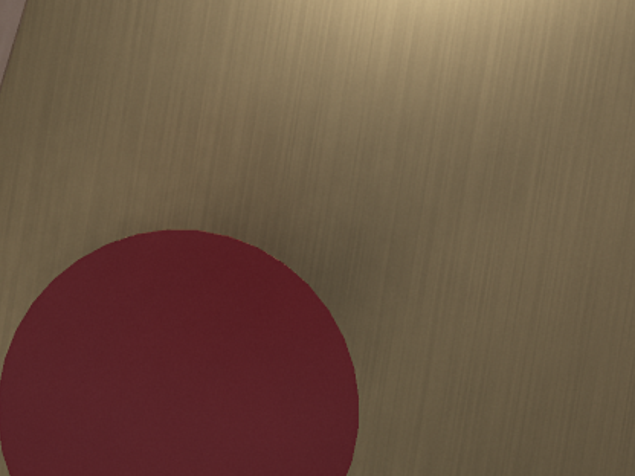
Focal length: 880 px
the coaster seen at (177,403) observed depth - 24.2 centimetres.
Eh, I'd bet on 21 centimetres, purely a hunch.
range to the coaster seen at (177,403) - 24.2 centimetres.
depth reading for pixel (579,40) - 25.3 centimetres.
